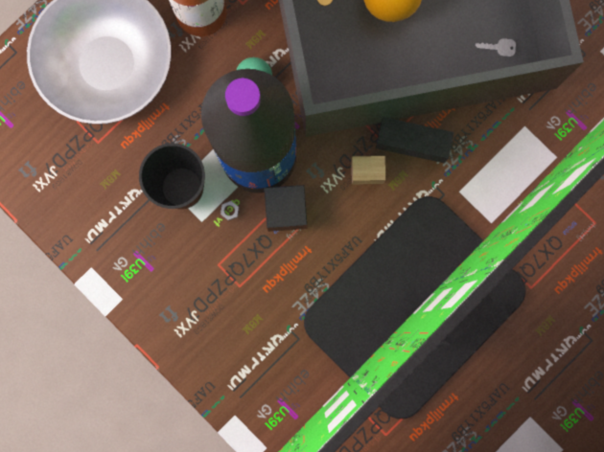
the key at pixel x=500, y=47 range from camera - 1.214 m
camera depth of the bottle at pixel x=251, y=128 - 0.935 m
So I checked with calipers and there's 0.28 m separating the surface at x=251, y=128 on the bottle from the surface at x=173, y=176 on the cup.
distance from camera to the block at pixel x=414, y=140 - 1.142 m
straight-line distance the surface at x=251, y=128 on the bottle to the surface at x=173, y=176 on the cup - 0.28 m
